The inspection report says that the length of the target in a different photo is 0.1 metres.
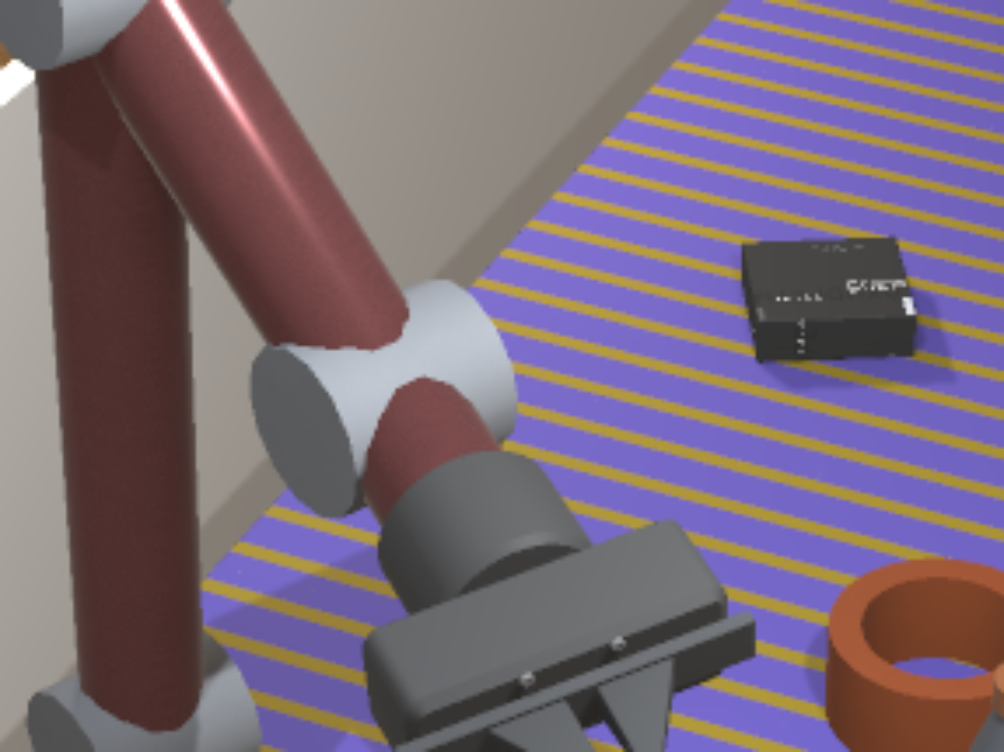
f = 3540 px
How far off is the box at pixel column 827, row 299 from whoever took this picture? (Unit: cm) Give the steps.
True size ~ 8.8 cm
Edge pixels: (747, 303), (911, 296)
Size in the image = sqrt((911 - 747)**2 + (303 - 296)**2) = 164 px
Depth = focal length * true size / size in the image = 3540 * 8.8 / 164 = 190.0 cm
